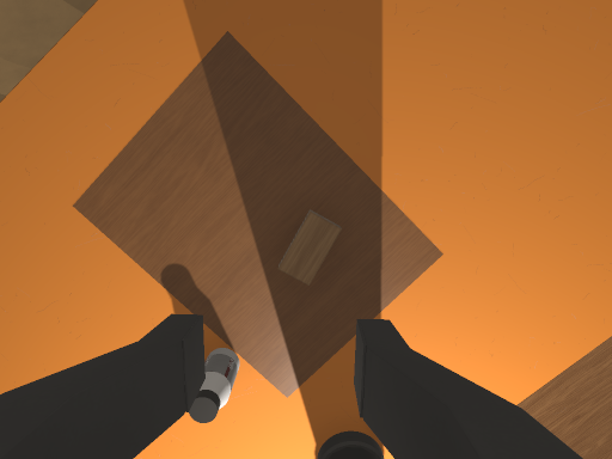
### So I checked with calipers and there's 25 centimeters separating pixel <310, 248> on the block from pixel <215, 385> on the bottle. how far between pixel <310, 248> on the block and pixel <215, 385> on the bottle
You said it's 25 centimeters.

